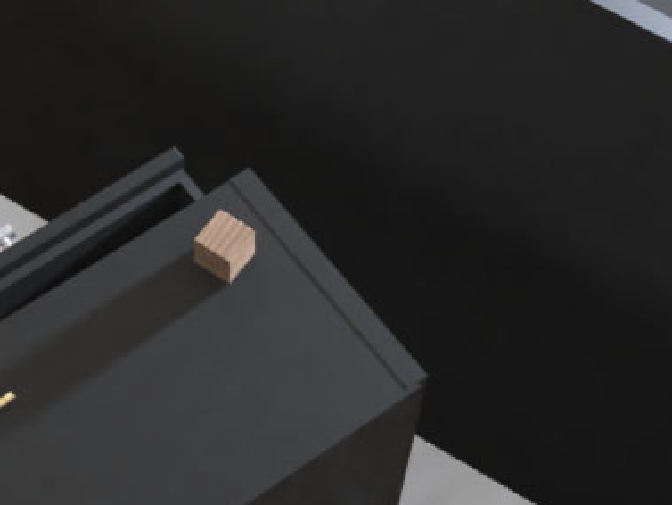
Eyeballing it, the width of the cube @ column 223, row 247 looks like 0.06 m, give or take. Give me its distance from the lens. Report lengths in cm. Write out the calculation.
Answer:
Real size ≈ 3.7 cm
Endpoints: (202, 231), (246, 261)
Size in pixels = √((246 − 202)² + (261 − 231)²) = 53 px
Focal length ≈ 1880 px
Distance = focal length × real size ÷ size in pixels = 1880 × 3.7 ÷ 53 = 131.2 cm
